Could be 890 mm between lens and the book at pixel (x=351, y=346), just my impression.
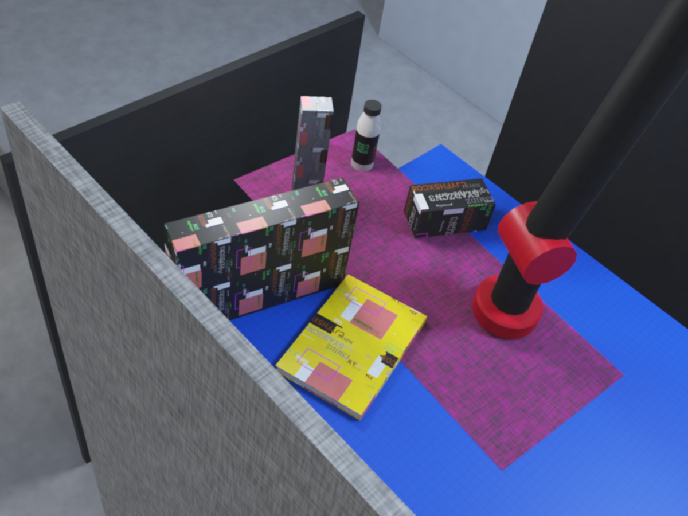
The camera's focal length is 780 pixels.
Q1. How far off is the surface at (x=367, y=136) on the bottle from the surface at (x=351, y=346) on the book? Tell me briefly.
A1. Looks like 409 mm.

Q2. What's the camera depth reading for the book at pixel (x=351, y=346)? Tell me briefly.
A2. 1164 mm or so.

